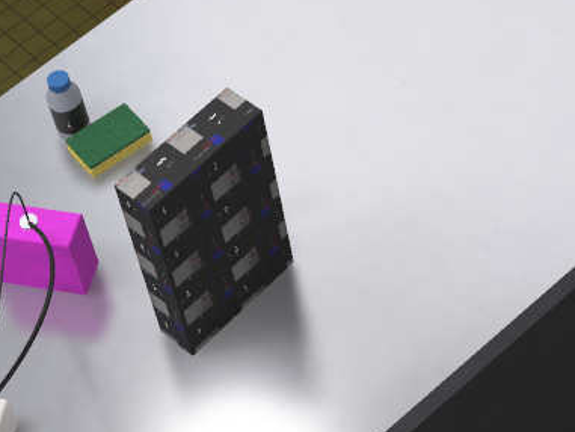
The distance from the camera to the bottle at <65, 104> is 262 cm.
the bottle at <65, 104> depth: 262 cm
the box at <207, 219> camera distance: 230 cm
